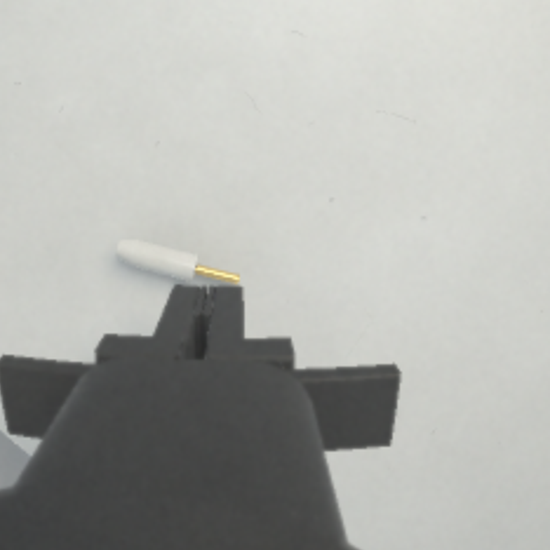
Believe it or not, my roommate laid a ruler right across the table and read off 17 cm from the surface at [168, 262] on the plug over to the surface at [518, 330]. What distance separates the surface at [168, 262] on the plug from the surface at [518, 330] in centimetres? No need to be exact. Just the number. 17
